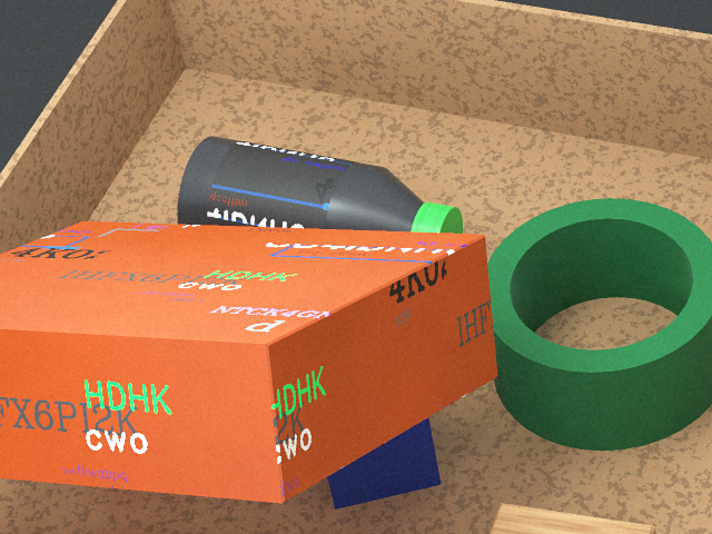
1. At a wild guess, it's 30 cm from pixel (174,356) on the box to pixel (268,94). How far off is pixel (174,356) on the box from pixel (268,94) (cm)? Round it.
39 cm
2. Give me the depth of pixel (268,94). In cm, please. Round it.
144 cm
